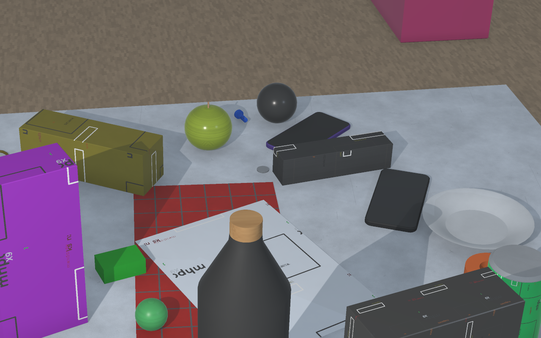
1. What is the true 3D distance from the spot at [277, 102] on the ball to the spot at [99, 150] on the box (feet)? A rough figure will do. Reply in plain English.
~1ft
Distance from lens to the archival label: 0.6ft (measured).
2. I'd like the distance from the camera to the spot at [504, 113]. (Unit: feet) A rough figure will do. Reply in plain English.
Close to 6ft.
